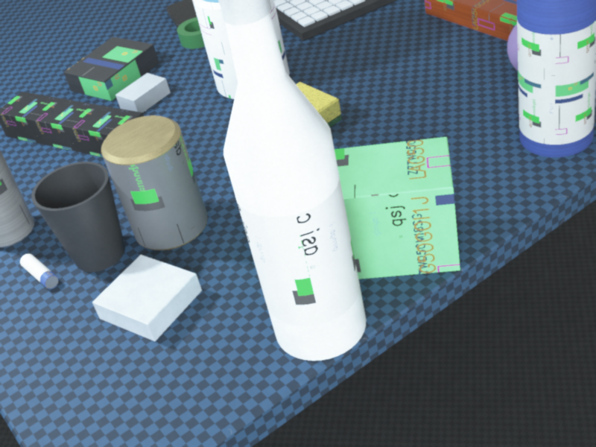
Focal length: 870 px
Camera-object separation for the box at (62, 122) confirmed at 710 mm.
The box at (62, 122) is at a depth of 710 mm.
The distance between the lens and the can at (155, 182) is 561 mm.
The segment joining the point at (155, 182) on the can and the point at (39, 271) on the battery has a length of 107 mm.
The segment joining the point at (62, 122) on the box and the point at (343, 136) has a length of 232 mm.
